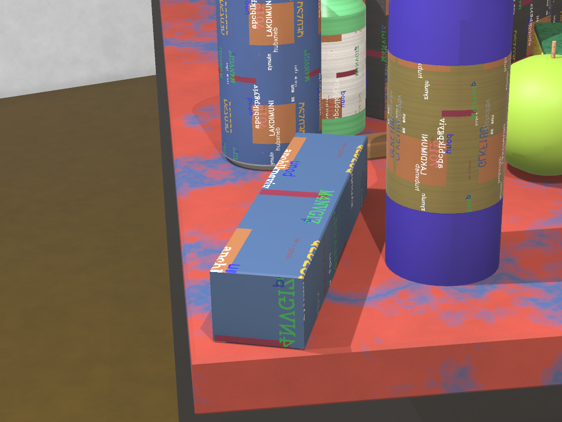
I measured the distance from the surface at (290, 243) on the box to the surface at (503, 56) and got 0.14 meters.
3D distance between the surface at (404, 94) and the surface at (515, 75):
0.17 meters.
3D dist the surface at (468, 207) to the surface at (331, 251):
0.075 meters.
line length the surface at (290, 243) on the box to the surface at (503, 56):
0.14 meters.
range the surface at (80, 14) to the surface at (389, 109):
3.762 meters.
